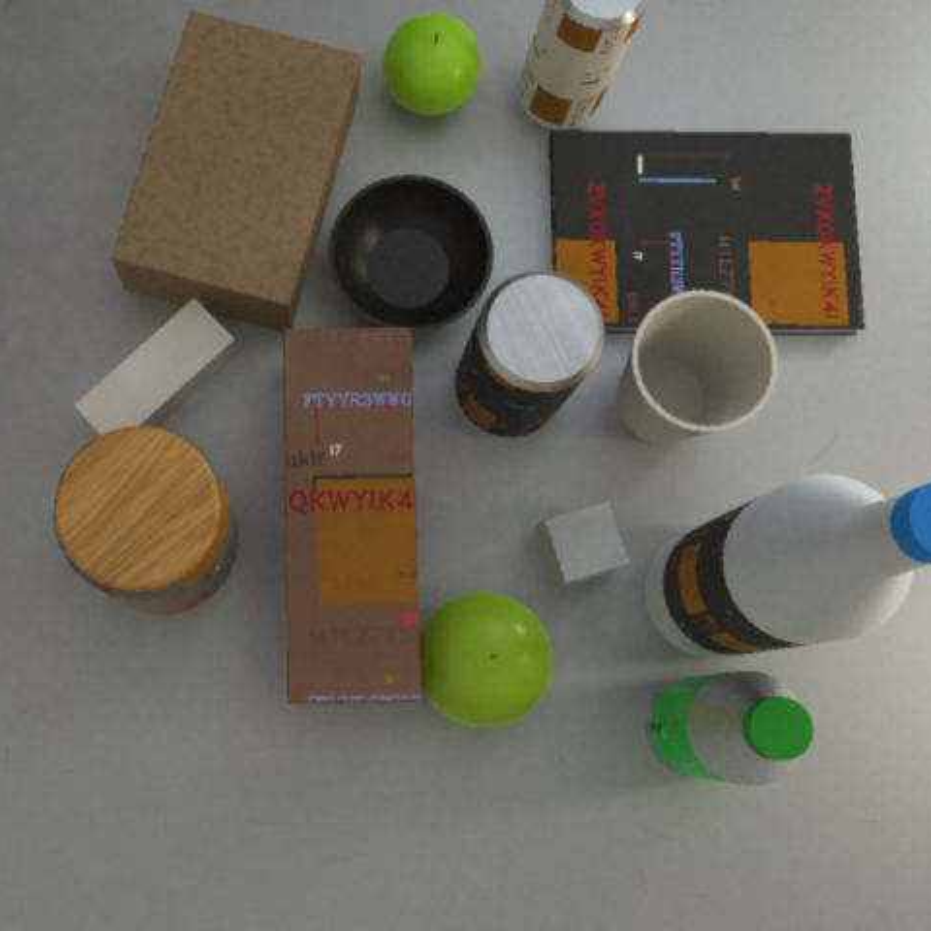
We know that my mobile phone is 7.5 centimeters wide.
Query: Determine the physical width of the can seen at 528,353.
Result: 6.1 centimeters
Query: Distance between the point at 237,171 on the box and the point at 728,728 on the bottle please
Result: 40.8 centimeters
